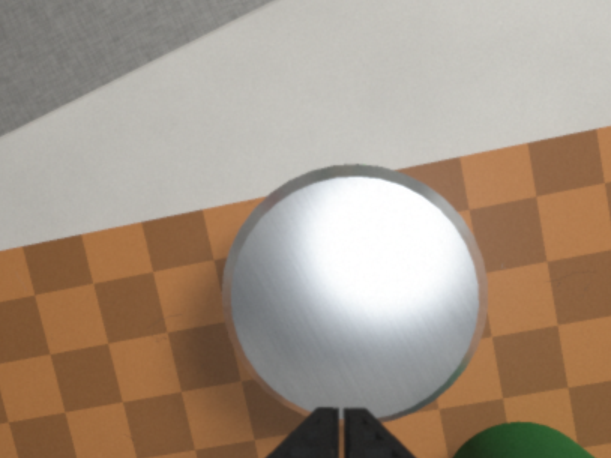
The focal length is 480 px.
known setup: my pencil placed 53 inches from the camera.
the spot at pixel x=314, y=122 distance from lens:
7.1 inches
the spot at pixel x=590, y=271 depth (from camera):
6.8 inches
